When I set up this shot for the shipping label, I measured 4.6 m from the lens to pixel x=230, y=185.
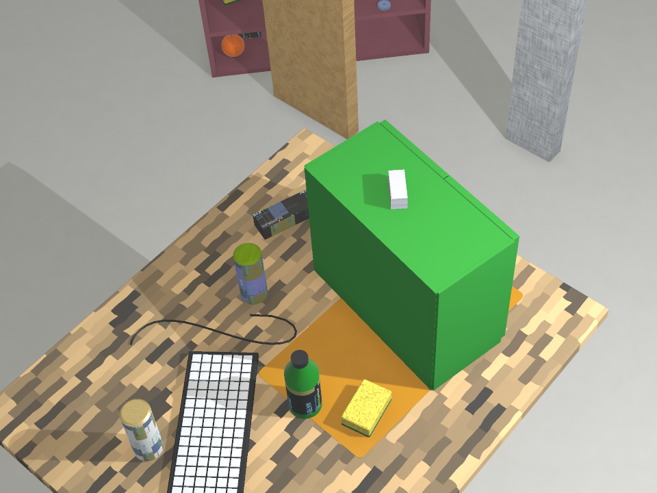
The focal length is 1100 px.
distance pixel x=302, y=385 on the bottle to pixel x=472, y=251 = 0.5 m
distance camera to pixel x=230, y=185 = 4.6 m
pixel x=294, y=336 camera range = 2.8 m
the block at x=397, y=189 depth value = 2.5 m
